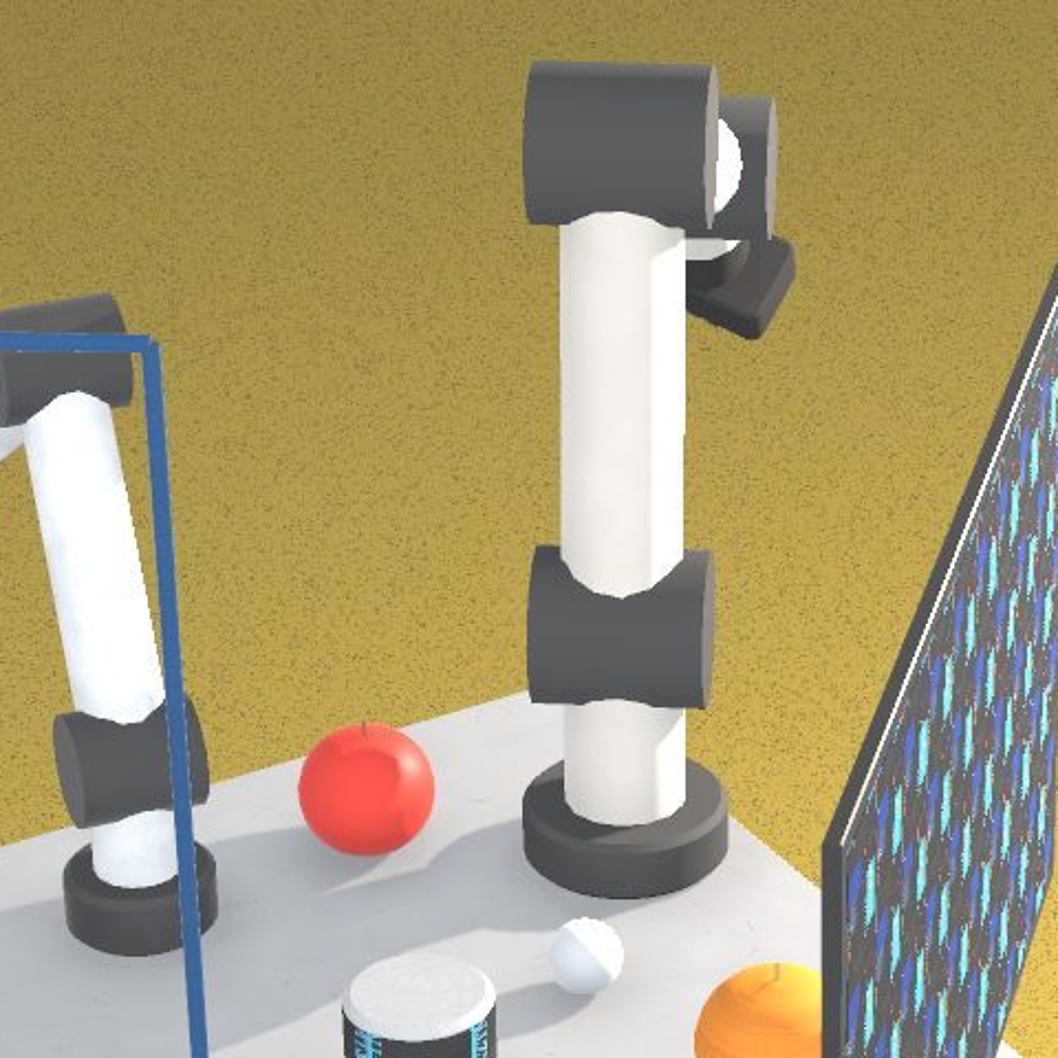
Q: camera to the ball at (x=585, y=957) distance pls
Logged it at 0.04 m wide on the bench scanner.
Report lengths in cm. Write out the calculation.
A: Actual span ≈ 4.0 cm (your figure)
Endpoints: (547, 956), (620, 956)
Span in pixels = 620 − 547 = 73 px
Focal length ≈ 4580 px
Distance = focal length × actual span / span in pixels = 4580 × 4.0 / 73 = 251.0 cm
